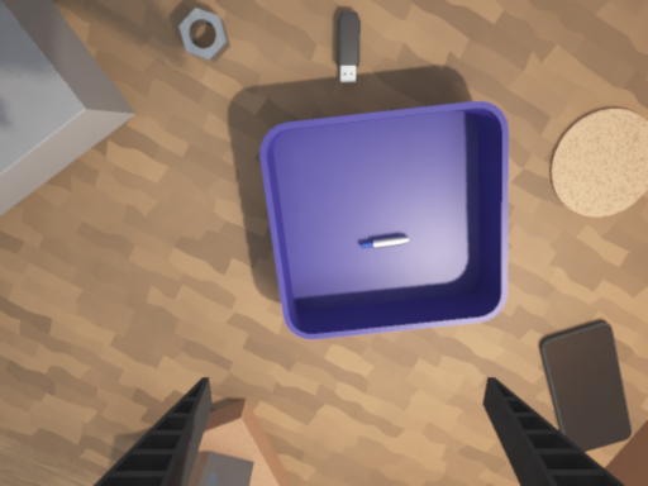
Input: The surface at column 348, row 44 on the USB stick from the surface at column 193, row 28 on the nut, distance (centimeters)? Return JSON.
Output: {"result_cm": 12.2}
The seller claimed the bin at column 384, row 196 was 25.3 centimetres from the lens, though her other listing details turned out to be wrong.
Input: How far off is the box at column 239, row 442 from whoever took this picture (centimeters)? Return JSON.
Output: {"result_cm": 40}
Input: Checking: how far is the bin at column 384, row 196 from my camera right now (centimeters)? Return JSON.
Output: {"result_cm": 36.6}
